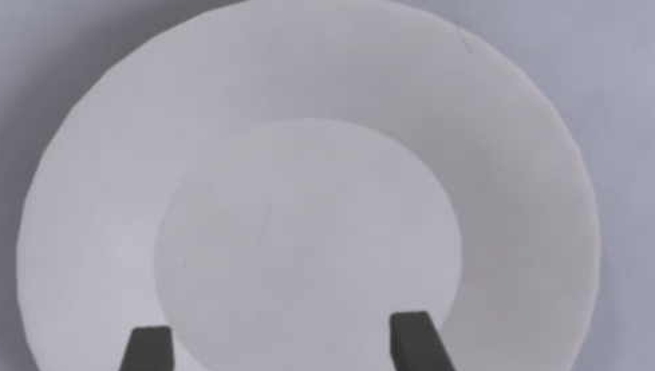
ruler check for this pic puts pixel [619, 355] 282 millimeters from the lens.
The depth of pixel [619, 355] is 282 millimeters.
